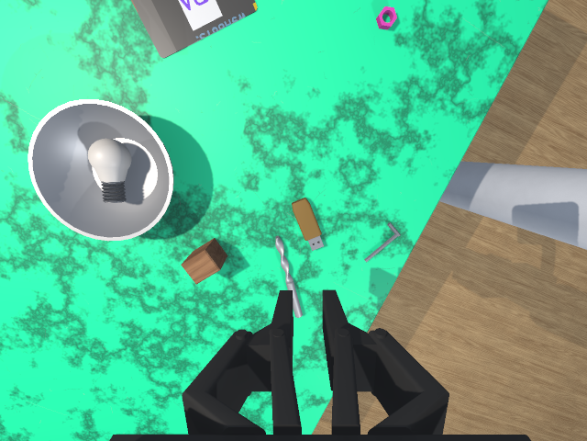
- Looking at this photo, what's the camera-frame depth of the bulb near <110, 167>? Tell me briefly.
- The bulb near <110, 167> sits about 21.3 cm away.
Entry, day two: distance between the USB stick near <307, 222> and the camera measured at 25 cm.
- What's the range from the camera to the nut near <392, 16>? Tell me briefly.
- That's 21.6 cm.
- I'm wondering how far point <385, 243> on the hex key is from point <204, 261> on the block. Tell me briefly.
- It comes to 16.5 cm.
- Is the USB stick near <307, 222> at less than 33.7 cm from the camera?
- Yes.
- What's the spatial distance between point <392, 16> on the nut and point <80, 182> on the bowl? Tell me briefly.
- It comes to 28.6 cm.
